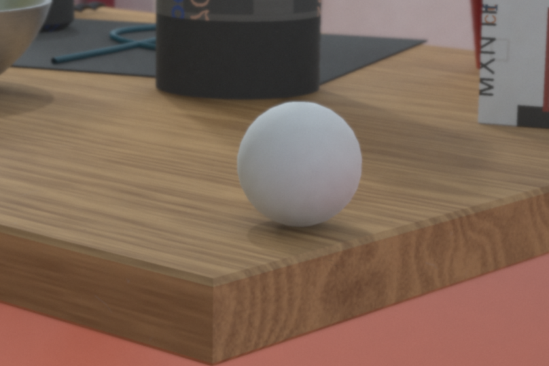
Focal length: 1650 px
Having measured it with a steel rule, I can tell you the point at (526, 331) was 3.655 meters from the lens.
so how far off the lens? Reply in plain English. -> It's 3.655 meters, as stated.
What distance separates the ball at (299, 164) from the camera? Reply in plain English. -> Depth: 0.738 meters.
